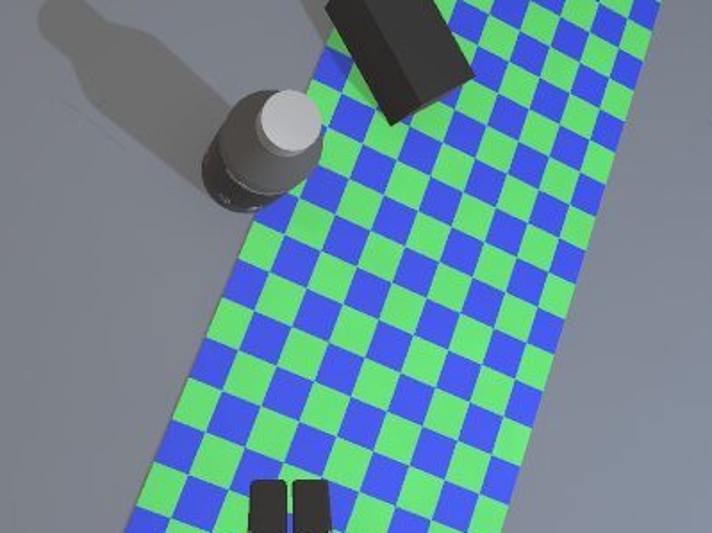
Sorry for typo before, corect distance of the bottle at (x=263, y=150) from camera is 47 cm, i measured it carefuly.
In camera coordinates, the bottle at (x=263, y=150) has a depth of 47 cm.
